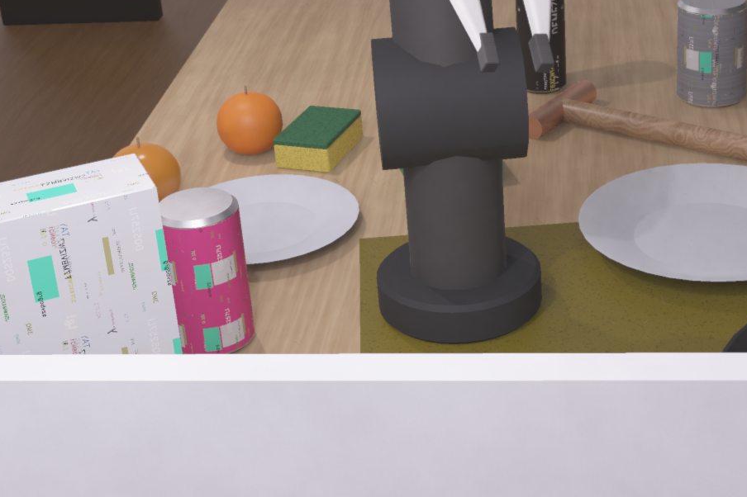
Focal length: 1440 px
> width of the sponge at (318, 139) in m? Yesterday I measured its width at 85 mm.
0.085
